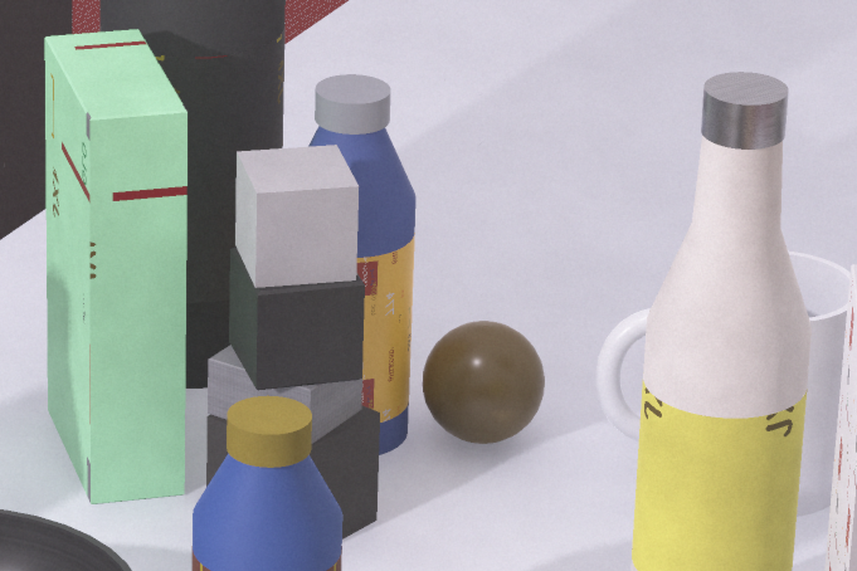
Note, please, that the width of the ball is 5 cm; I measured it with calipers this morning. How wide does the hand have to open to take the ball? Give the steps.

Actual span = 5.0 cm (given)
Answer: 5.0 cm
